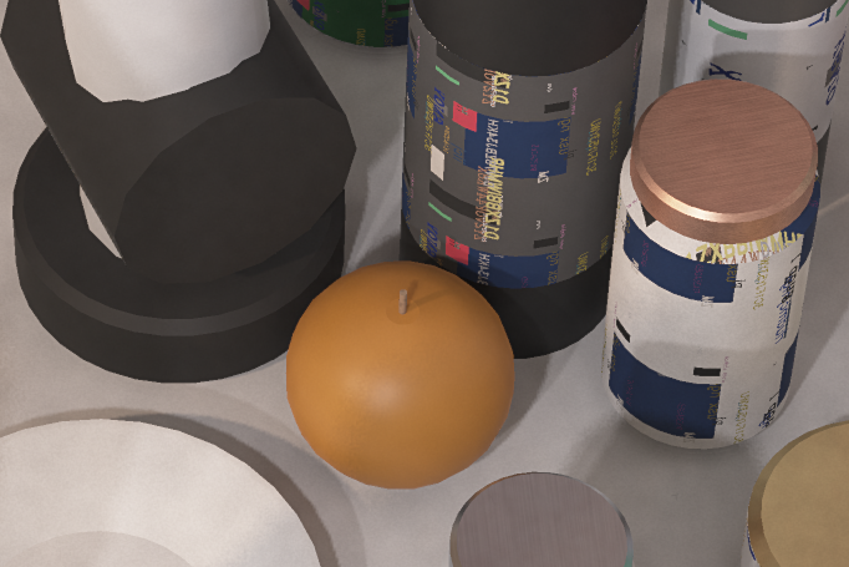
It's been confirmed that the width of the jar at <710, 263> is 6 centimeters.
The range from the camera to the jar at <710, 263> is 138 centimeters.
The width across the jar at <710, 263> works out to 6 centimeters.
